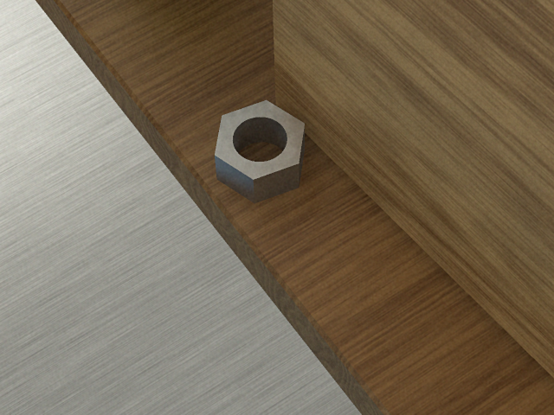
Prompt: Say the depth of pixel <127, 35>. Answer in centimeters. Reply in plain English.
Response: I'd estimate 74.8 centimeters.

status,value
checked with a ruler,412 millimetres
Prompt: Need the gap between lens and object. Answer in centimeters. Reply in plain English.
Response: 41.2 centimeters, as you mentioned.

